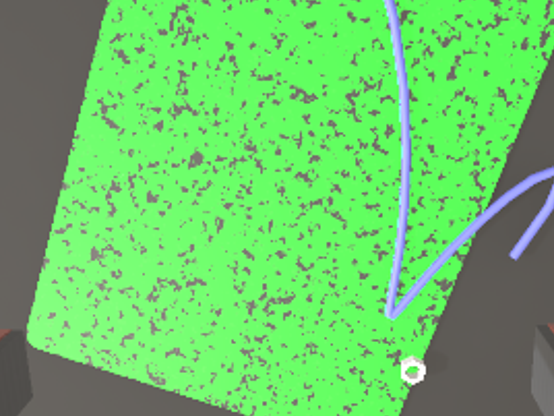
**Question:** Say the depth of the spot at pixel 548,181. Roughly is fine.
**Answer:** Approximately 14in.

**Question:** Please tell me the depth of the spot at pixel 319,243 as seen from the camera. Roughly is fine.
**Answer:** Approximately 15in.

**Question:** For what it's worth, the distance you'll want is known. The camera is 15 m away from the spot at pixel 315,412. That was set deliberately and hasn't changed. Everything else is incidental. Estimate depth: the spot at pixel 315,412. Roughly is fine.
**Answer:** I think there's been a mix-up: it looks like 15in, not 15 m.

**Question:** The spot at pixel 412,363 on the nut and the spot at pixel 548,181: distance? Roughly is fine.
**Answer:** Approximately 5in.

